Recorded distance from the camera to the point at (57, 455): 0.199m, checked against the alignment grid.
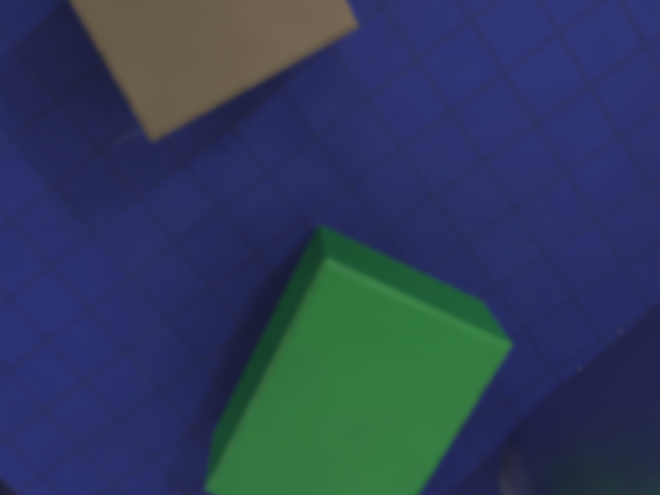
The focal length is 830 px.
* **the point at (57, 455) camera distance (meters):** 0.199
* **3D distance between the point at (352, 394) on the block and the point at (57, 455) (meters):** 0.082
